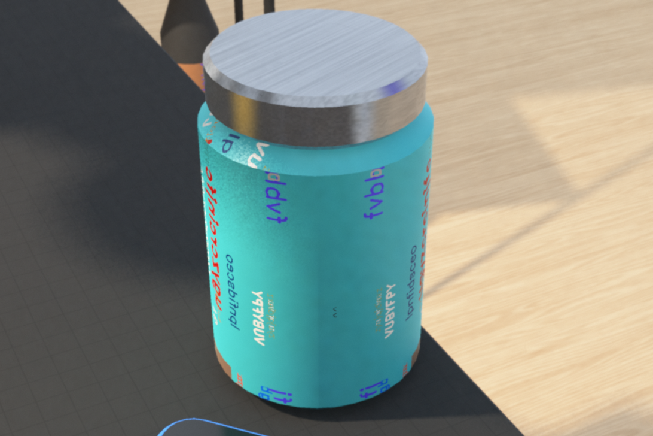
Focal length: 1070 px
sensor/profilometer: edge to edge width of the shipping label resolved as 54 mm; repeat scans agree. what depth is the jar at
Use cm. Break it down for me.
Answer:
Real span ≈ 6.3 cm
Edges: (204, 209), (427, 209)
Apparent span = 427 - 204 = 223 px
Distance = focal length · real span / apparent span = 1070 · 6.3 / 223 = 30.2 cm
